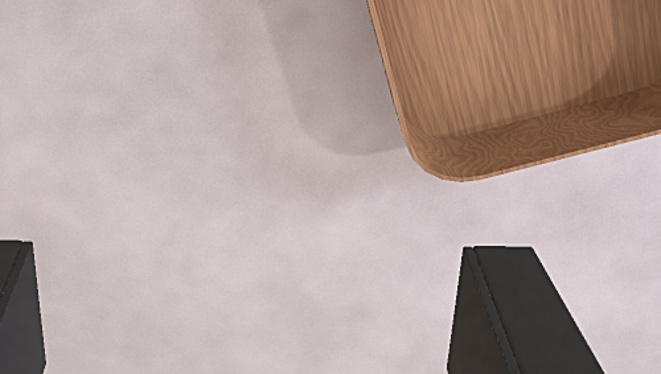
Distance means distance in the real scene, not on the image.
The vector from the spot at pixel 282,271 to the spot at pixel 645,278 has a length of 18.5 cm.
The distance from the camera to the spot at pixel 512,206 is 45.7 cm.
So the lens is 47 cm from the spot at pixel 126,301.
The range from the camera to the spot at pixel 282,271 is 46.7 cm.
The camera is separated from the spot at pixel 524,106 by 42.3 cm.
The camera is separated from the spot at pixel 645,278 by 48.5 cm.
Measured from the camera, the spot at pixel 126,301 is 47 cm away.
